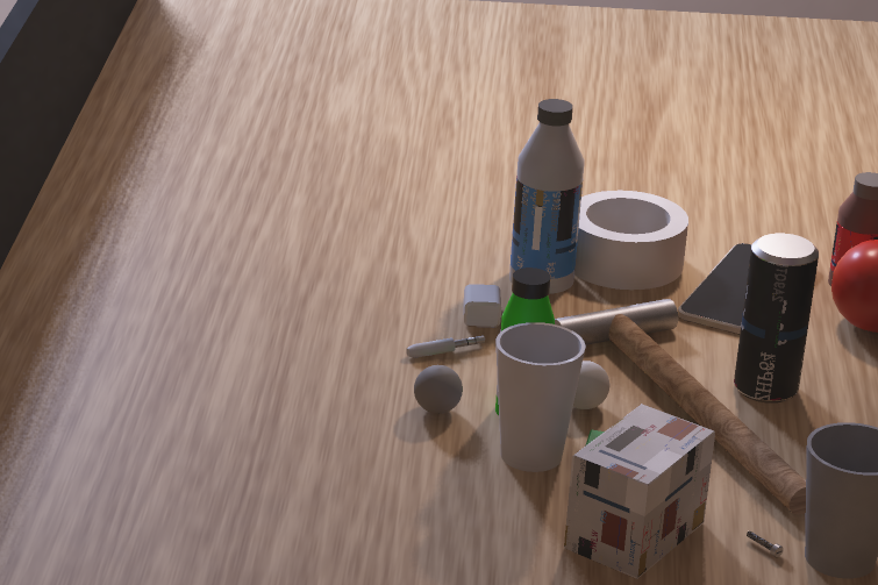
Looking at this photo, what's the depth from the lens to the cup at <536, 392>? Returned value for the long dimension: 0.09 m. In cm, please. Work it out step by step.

Actual size: about 9.0 cm, as given
Edges: (540, 322), (540, 471)
Size in pixels = 471 - 322 = 149 px
Focal length: about 2300 px
Depth = focal length * actual size / size in pixels = 2300 * 9.0 / 149 = 138.9 cm
